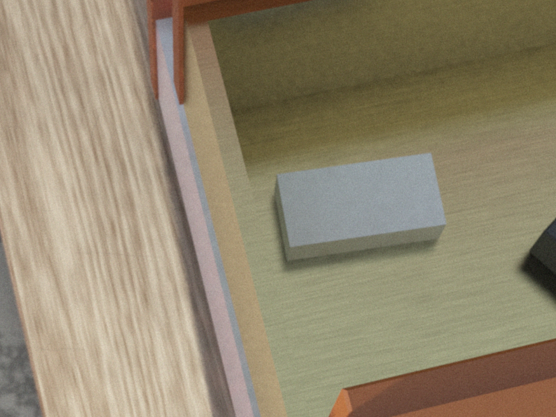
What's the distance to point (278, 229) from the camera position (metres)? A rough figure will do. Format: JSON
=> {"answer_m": 0.66}
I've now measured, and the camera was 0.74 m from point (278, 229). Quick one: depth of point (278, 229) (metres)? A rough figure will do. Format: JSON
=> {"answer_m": 0.74}
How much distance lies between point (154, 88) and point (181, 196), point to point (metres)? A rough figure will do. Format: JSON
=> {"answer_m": 0.07}
